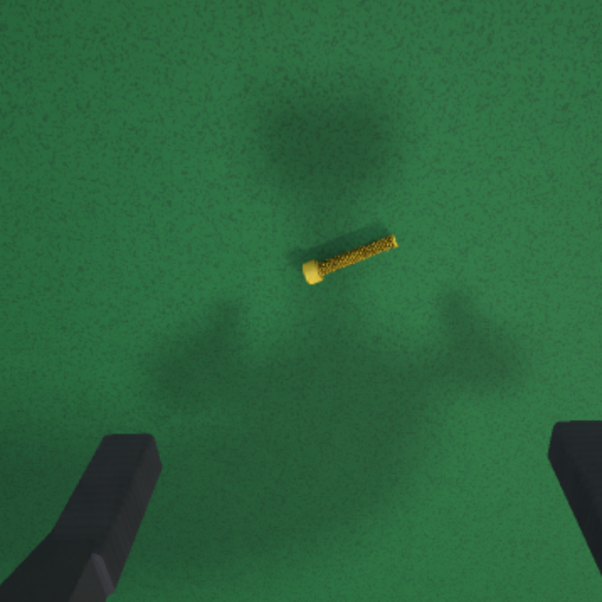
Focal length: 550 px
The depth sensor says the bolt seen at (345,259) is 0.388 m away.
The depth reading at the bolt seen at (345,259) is 0.388 m.
